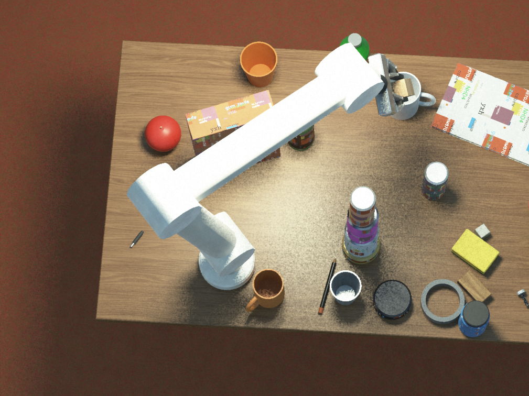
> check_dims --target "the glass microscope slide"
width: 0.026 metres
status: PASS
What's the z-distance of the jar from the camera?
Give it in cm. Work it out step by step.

True size ≈ 6.1 cm
Opposite edges: (461, 313), (487, 324)
Size in pixels = √((487 - 461)² + (324 - 313)²) = 28 px
Focal length ≈ 1760 px
Distance from the camera = focal length · true size / size in pixels = 1760 · 6.1 / 28 = 383.4 cm
